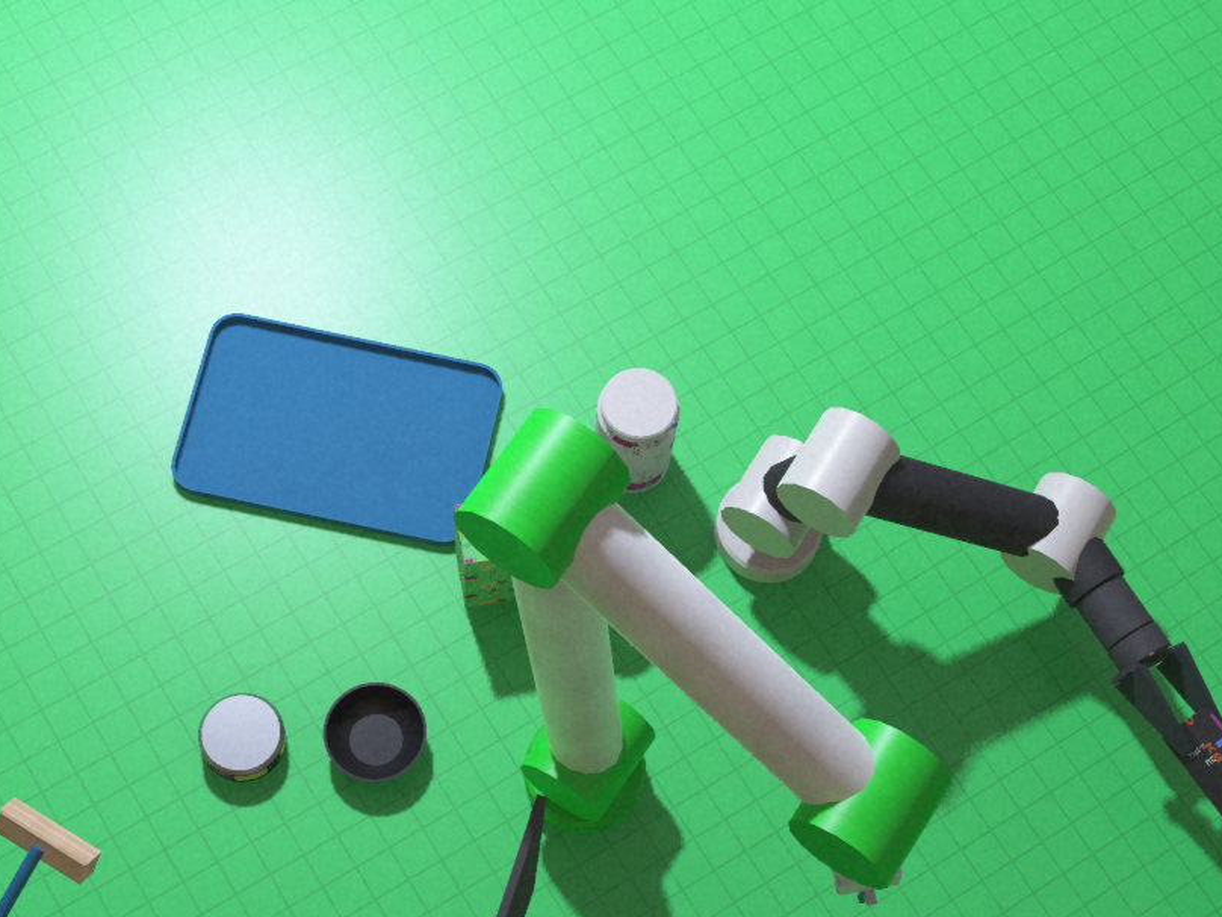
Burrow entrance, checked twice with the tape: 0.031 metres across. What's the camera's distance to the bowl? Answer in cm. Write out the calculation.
Physical size ~ 10.1 cm
Opposite edges: (324, 732), (425, 732)
Size in the image = 425 - 324 = 101 px
Focal length ~ 2300 px
Distance = focal length * physical size / size in the image = 2300 * 10.1 / 101 = 230.0 cm
